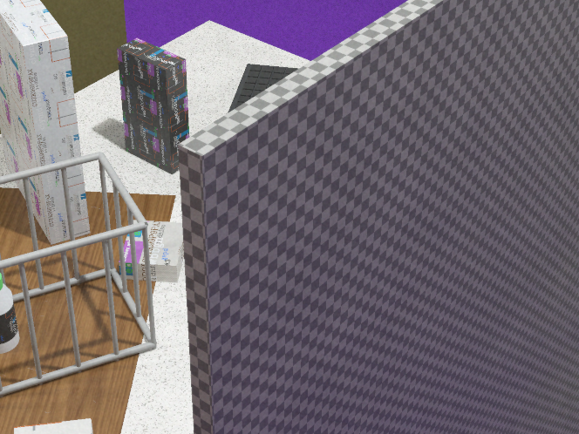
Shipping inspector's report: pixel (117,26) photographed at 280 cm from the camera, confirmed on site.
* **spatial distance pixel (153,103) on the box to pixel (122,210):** 20 cm
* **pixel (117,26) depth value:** 280 cm
